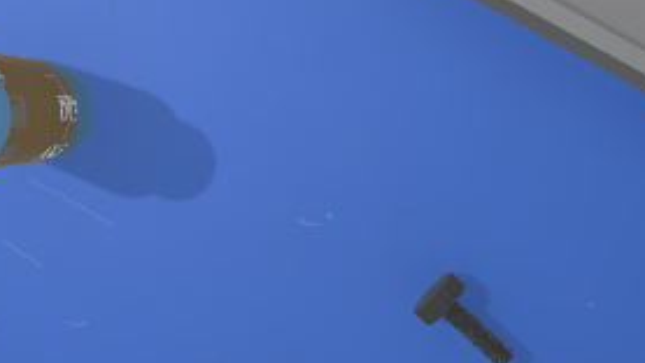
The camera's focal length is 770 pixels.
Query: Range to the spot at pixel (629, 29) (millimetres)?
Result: 311 millimetres
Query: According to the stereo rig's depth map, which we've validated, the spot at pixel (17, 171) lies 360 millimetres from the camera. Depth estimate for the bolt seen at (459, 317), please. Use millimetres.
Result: 319 millimetres
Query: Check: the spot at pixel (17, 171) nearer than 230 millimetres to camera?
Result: no
